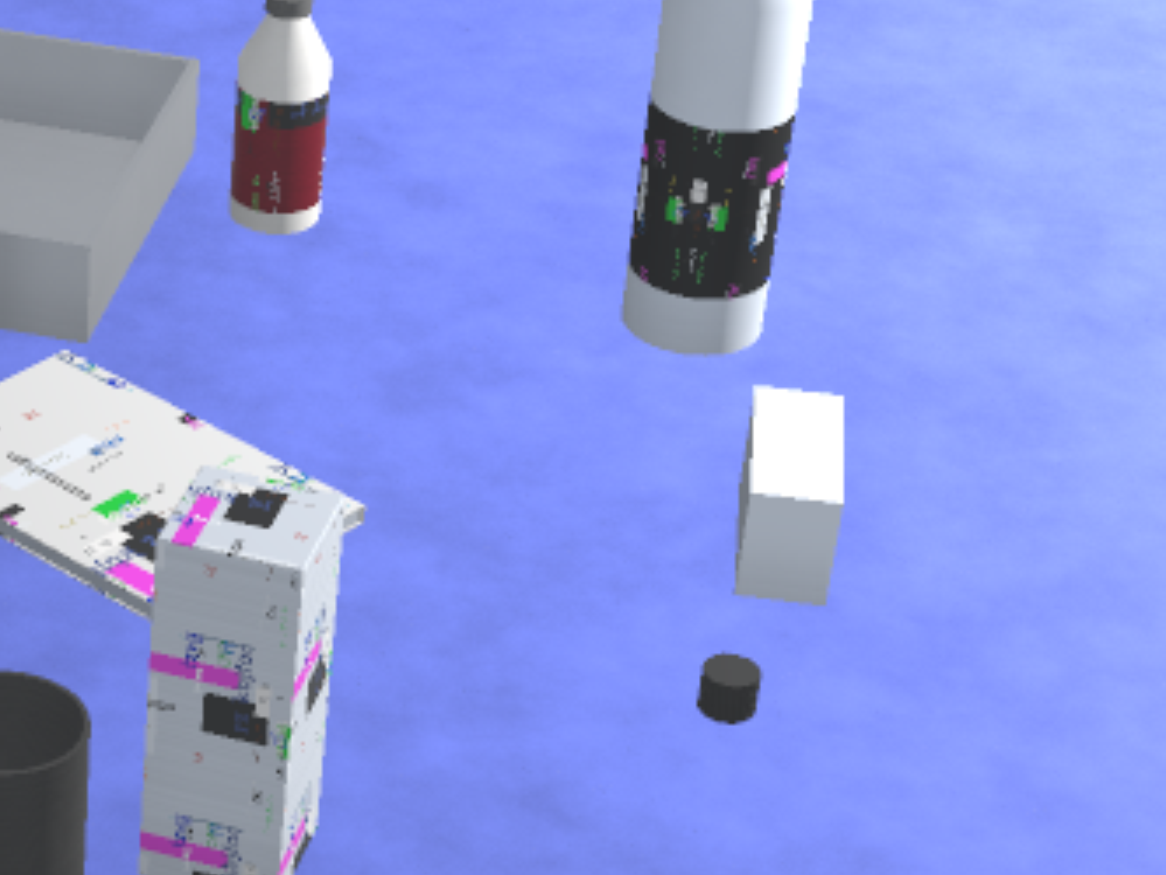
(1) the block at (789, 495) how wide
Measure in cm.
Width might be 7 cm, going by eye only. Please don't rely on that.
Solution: 6
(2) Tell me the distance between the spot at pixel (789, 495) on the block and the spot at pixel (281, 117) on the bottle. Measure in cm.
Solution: 49
